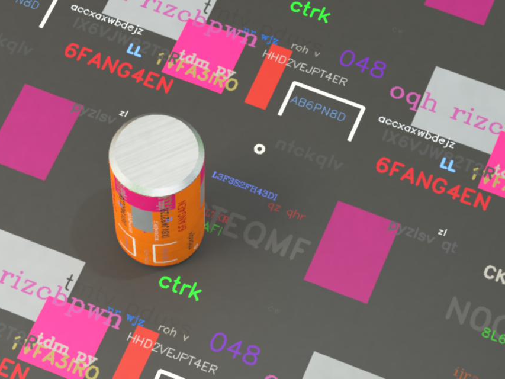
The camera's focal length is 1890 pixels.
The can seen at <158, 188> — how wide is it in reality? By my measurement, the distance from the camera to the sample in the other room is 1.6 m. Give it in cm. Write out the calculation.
Distance ≈ 132.4 cm
Opposite edges: (112, 189), (203, 189)
Size in pixels = 203 − 112 = 91 px
True size = distance × size in pixels ÷ focal length = 132.4 × 91 ÷ 1890 = 6.4 cm
